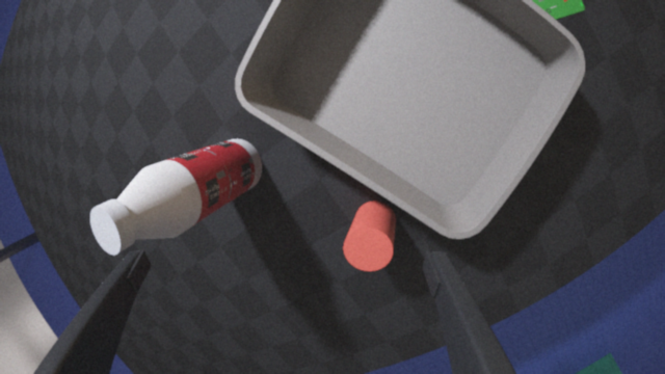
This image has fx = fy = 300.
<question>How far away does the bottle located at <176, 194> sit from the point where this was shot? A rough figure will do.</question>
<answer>about 0.17 metres</answer>
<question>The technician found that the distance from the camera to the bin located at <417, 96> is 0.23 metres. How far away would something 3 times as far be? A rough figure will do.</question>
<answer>0.69 metres</answer>
